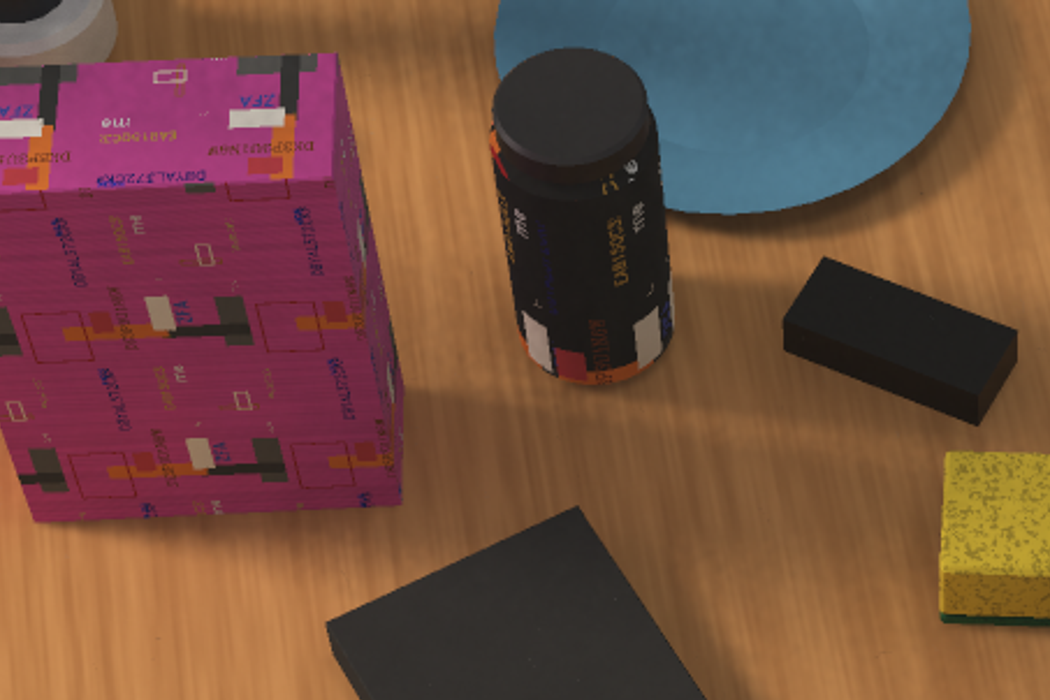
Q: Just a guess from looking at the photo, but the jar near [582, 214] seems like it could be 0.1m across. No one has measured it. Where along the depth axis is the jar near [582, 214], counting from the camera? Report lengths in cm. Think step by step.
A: Real size ≈ 6.7 cm
Edges: (504, 227), (664, 204)
Size in the image = sqrt((664 - 504)^2 + (227 - 204)^2) = 162 px
Focal length ≈ 3650 px
Distance = focal length * real size / size in the image = 3650 * 6.7 / 162 = 151.0 cm
